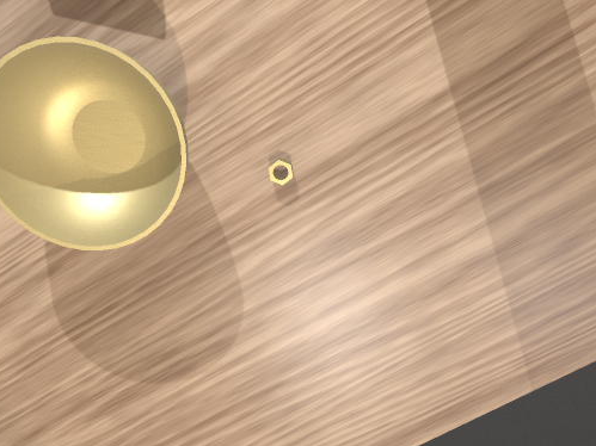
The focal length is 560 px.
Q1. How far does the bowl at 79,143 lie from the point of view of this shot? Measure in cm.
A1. roughly 39.9cm

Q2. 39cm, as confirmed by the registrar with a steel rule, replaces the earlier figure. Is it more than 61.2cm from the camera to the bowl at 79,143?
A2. nope

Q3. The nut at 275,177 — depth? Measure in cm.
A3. roughly 39cm

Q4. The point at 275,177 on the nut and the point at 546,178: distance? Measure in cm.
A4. roughly 19.1cm

